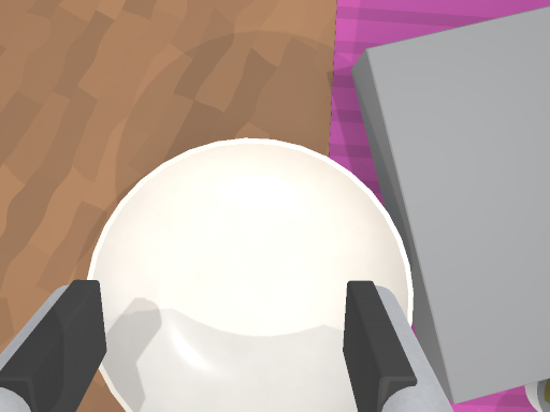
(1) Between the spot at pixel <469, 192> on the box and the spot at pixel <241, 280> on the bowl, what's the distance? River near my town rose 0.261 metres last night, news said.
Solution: Straight-line distance, the spot at pixel <469, 192> on the box to the spot at pixel <241, 280> on the bowl: 0.153 metres.
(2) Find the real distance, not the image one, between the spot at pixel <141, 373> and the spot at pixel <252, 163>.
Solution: The direct distance between the spot at pixel <141, 373> and the spot at pixel <252, 163> works out to 0.146 metres.
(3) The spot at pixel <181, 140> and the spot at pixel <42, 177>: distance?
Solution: A string stretched from the spot at pixel <181, 140> to the spot at pixel <42, 177> would measure 0.094 metres.
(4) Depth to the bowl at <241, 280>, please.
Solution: The distance from the camera to the bowl at <241, 280> is 0.33 metres.
